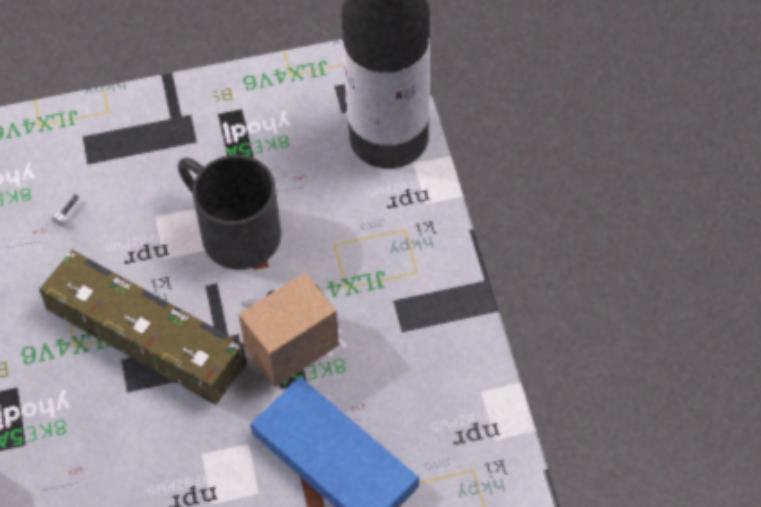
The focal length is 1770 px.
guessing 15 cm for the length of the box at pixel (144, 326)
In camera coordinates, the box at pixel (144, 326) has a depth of 152 cm.
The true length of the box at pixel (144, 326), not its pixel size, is 19 cm.
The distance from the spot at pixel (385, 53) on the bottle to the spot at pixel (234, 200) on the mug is 22 cm.
